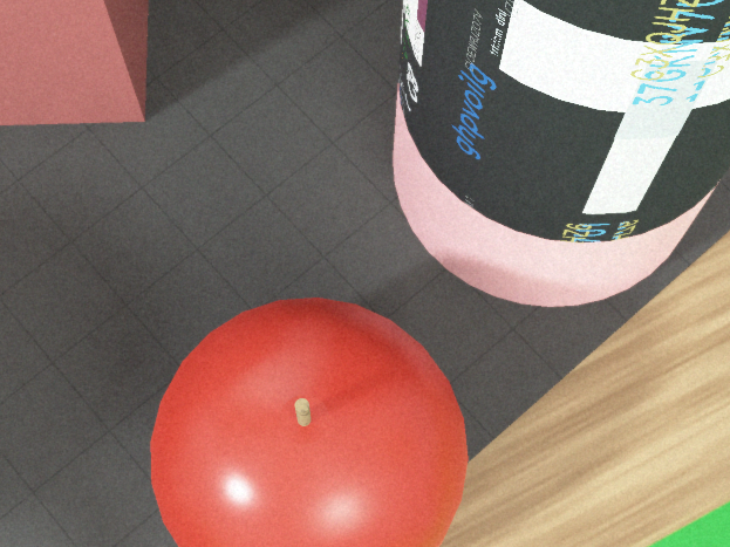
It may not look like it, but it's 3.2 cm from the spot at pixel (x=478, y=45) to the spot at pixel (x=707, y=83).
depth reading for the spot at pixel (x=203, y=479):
18.8 cm
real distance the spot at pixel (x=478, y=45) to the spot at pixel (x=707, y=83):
3.2 cm
